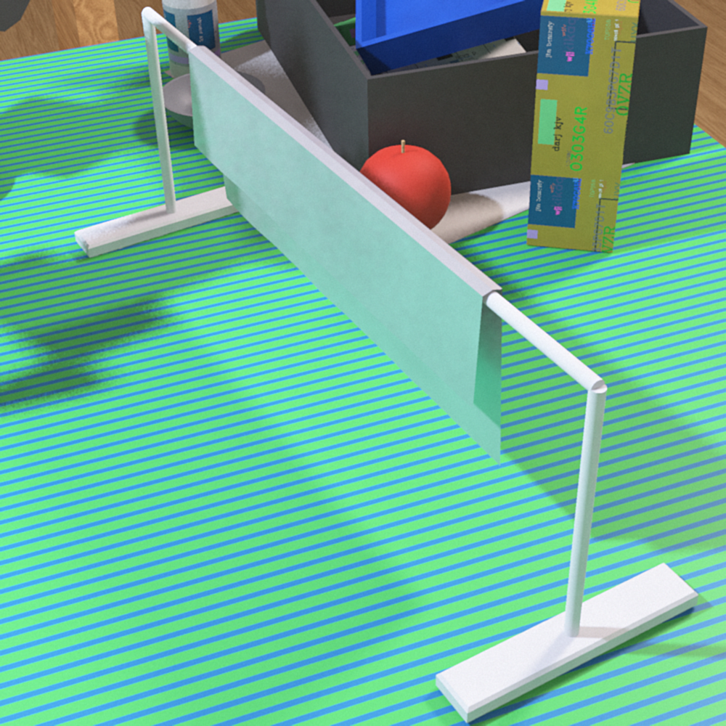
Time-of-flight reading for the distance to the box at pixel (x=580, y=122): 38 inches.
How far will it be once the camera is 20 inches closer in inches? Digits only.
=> 18
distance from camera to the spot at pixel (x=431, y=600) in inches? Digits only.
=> 29.5
